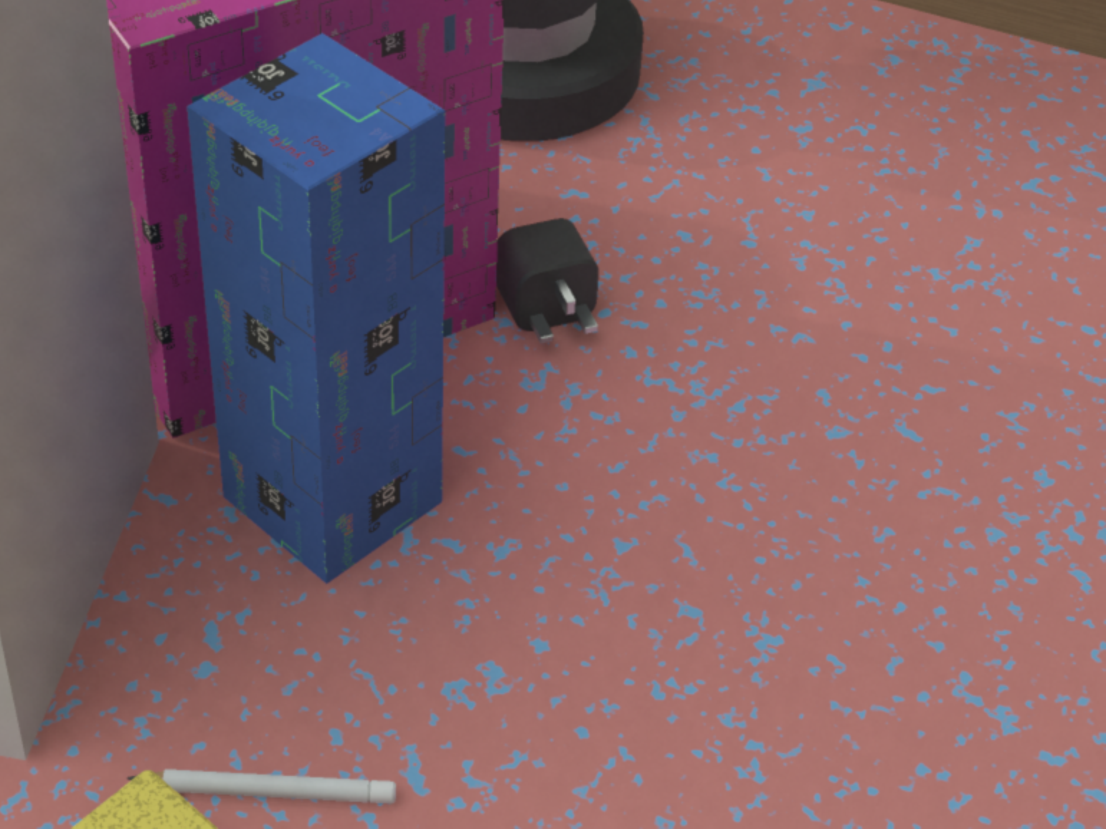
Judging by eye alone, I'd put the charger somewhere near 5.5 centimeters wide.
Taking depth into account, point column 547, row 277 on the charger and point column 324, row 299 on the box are 21.9 centimeters apart.
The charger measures 4.7 centimeters across.
